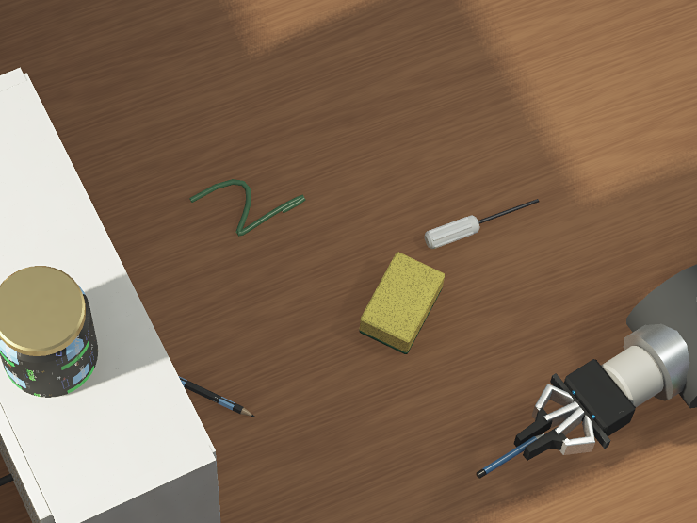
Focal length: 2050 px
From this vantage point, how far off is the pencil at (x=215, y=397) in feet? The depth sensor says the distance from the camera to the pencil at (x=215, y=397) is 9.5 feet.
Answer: 9.5 feet
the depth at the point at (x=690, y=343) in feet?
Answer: 9.1 feet
